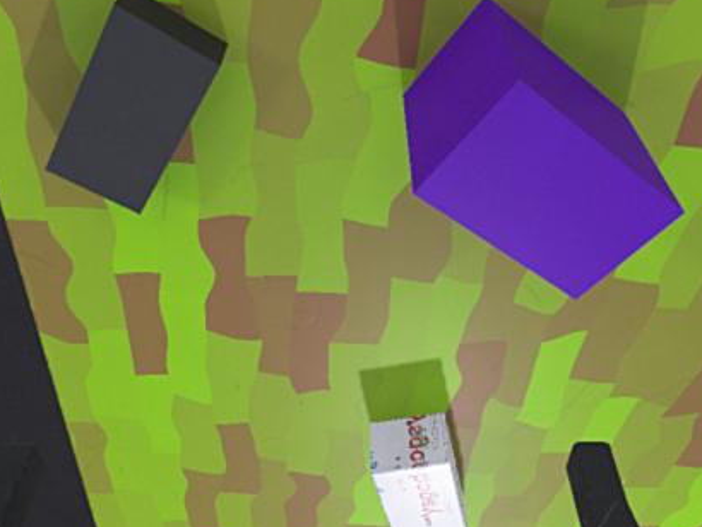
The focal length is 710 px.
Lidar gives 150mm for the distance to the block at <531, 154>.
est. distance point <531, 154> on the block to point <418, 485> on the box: 159mm
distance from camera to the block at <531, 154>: 150mm
